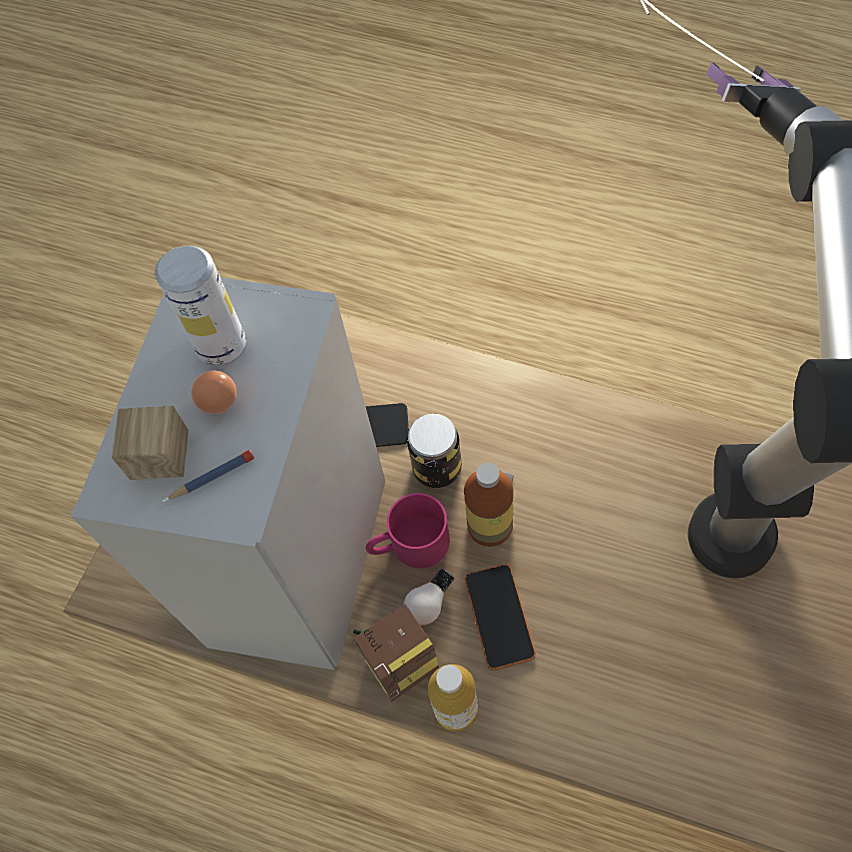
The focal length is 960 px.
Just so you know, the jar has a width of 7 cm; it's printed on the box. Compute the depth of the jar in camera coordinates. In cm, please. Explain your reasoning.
Physical size = 7.0 cm (your figure)
Opposite edges: (409, 453), (458, 448)
Apparent size = √((458 − 409)² + (453 − 448)²) = 49 px
Depth = focal length × physical size / apparent size = 960 × 7.0 / 49 = 137.1 cm
